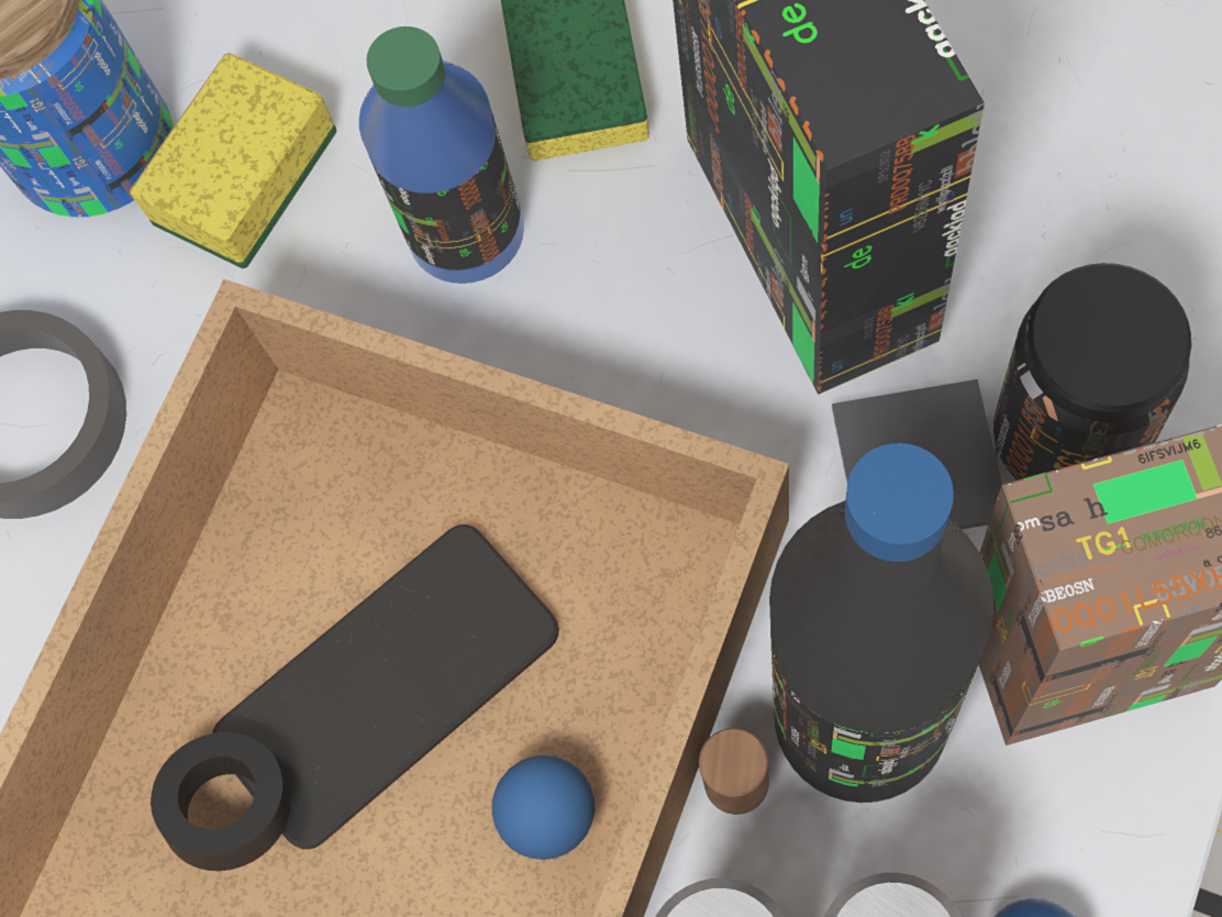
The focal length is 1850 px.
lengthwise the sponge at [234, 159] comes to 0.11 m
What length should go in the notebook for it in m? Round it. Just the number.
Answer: 0.11
